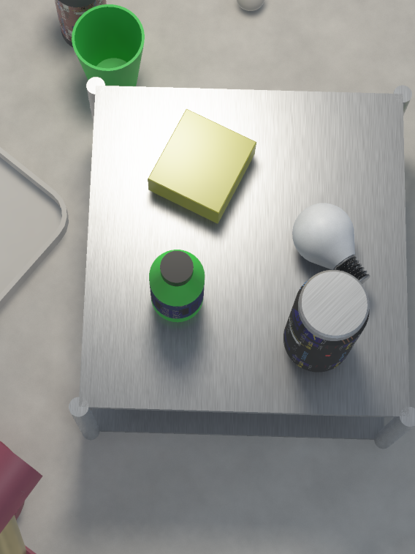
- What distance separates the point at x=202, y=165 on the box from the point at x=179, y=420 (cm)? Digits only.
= 29.4
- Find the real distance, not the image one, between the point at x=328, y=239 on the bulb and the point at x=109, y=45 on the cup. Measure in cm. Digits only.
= 41.2
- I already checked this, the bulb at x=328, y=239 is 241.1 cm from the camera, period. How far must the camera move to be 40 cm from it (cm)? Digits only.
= 201.1
